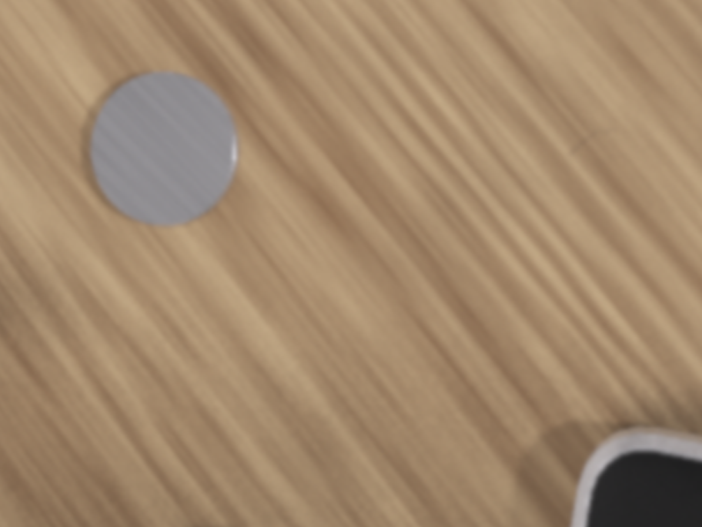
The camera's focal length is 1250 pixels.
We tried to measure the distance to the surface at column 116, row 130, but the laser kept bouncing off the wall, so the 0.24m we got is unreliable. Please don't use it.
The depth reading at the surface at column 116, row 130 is 0.211m.
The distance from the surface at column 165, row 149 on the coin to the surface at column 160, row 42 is 0.018m.
